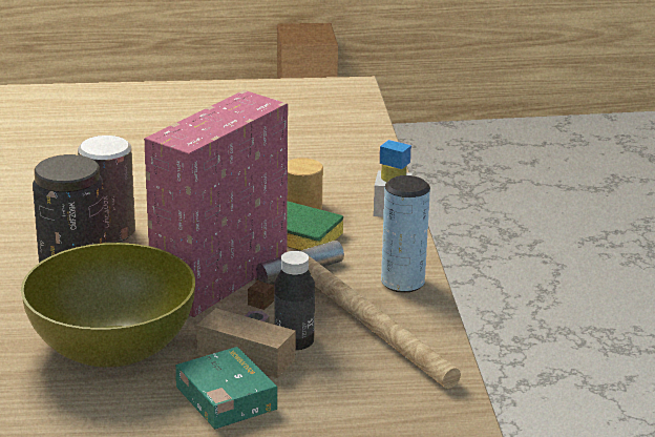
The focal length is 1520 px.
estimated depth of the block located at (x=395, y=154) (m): 1.96
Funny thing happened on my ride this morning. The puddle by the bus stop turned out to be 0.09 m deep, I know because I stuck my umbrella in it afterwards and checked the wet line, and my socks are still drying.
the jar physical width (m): 0.08
